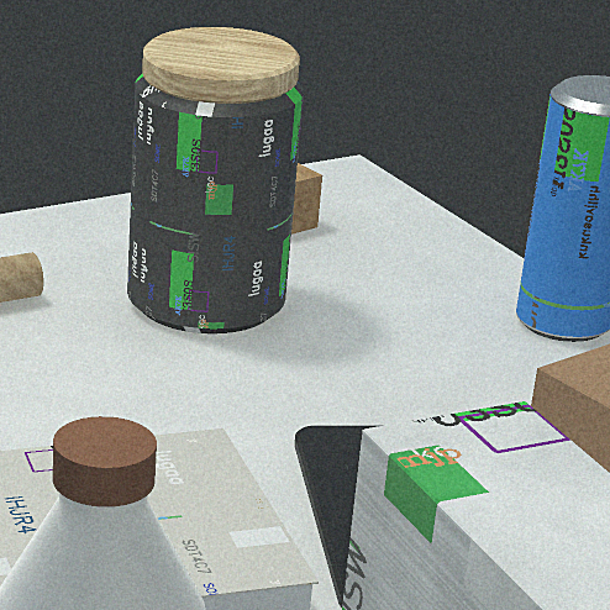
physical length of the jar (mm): 162
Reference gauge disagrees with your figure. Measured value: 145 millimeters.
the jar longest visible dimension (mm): 145
